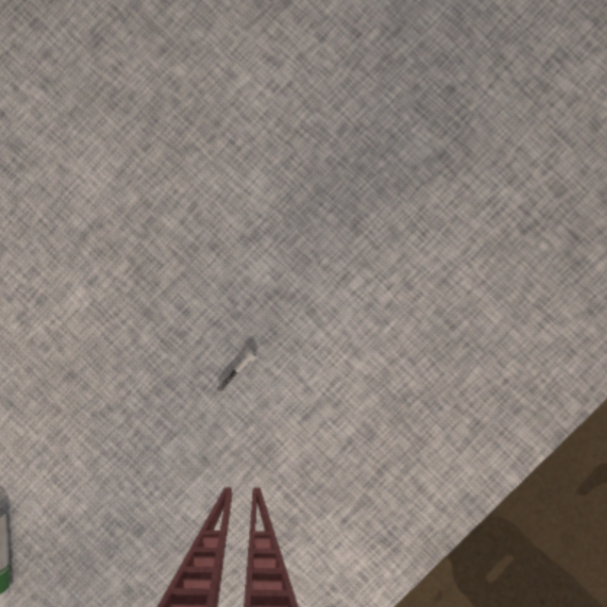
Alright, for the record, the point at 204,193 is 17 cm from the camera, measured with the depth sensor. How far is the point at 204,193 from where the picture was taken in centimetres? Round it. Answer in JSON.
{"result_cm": 17}

